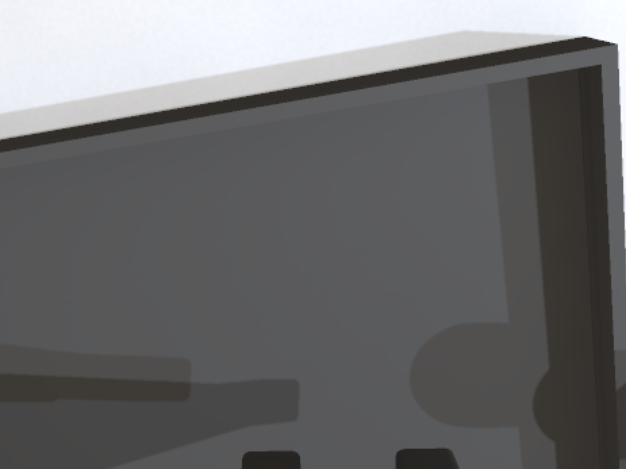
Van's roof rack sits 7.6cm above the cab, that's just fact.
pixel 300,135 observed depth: 12.3cm
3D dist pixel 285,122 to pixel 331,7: 1.9cm
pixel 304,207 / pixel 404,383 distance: 3.8cm
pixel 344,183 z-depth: 12.6cm
